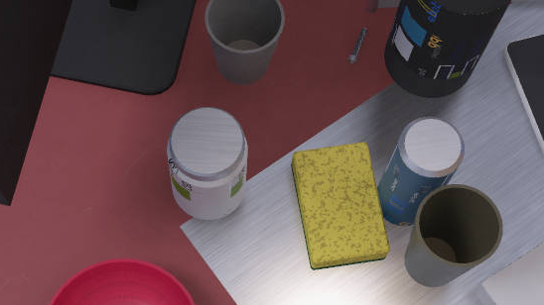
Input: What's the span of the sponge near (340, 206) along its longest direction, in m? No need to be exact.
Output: About 0.11 m.
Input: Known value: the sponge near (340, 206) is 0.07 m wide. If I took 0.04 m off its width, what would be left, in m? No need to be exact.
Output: 0.03 m.
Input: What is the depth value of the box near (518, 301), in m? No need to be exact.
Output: About 0.8 m.
